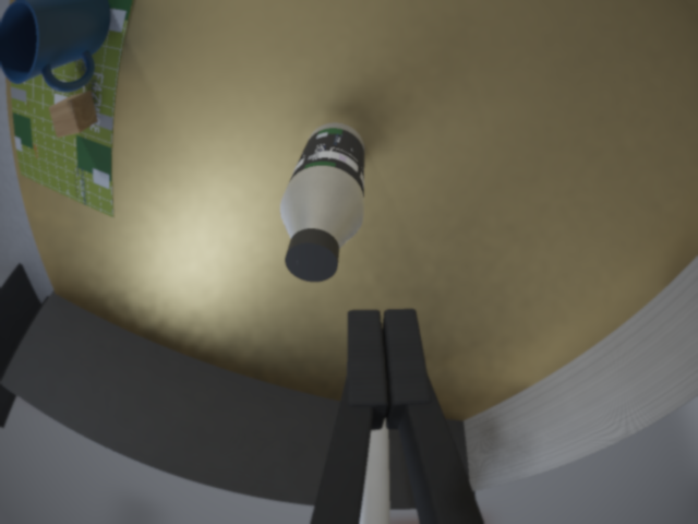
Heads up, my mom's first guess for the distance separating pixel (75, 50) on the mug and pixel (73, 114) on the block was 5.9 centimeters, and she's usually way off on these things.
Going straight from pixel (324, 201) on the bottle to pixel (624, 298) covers 59.1 centimeters.
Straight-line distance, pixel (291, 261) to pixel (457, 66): 21.8 centimeters.
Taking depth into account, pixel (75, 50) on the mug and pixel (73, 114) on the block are 7.5 centimeters apart.
